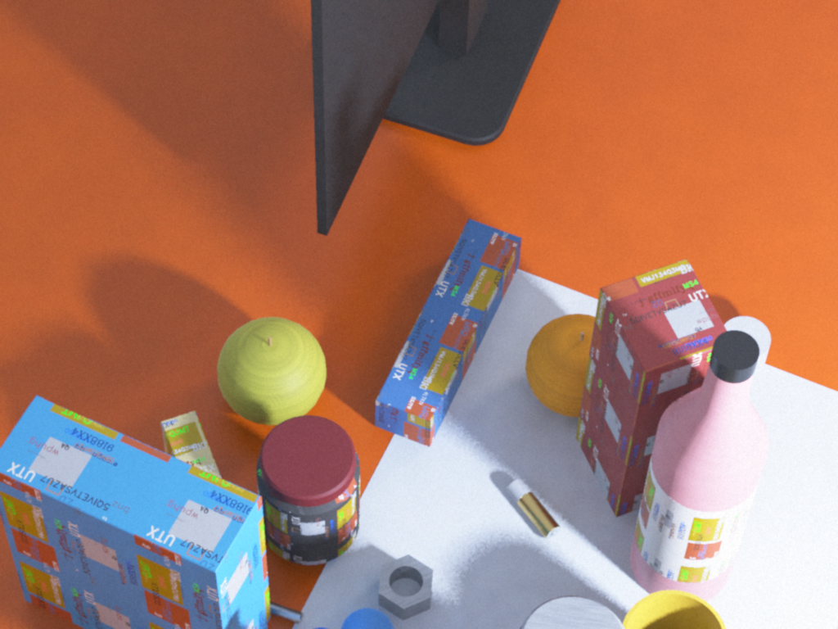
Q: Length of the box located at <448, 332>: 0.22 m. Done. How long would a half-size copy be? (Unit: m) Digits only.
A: 0.11
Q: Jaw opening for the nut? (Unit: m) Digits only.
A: 0.04
